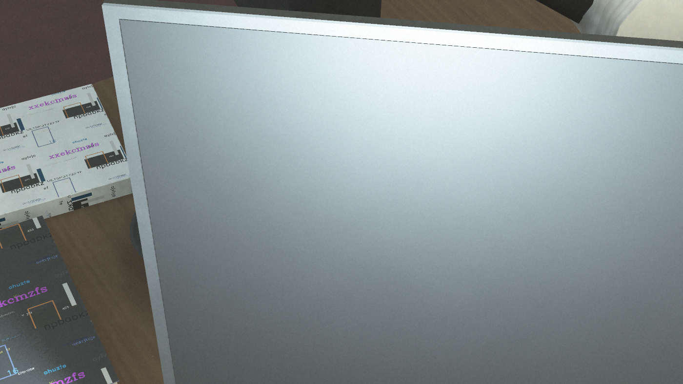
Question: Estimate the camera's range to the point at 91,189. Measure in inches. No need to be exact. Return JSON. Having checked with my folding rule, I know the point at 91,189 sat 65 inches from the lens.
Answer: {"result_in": 65}

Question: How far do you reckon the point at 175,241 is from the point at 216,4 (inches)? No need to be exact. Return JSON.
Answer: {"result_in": 93}

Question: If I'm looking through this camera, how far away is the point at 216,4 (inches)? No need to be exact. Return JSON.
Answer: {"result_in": 132}

